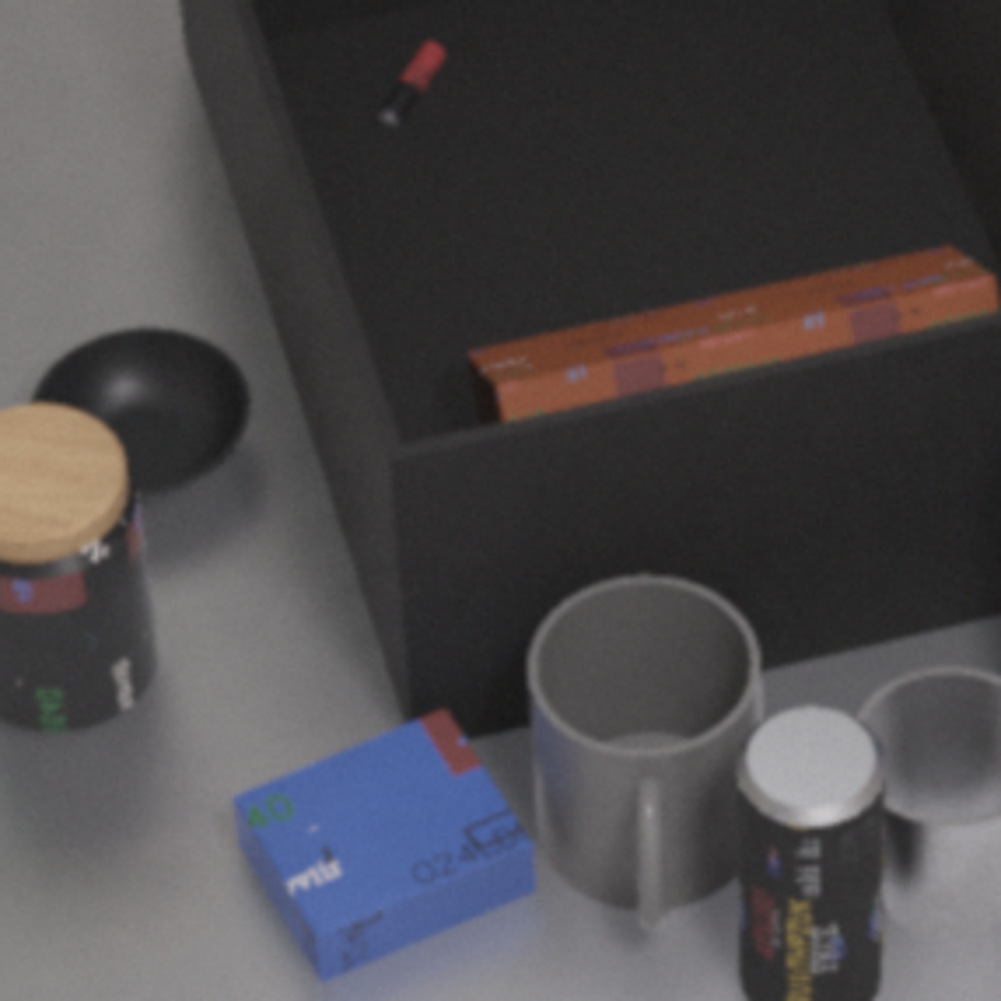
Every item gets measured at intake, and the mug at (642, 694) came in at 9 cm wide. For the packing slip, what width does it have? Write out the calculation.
Actual size ≈ 9.0 cm (from the question)
No estimate is needed, so the answer is 9.0 cm.
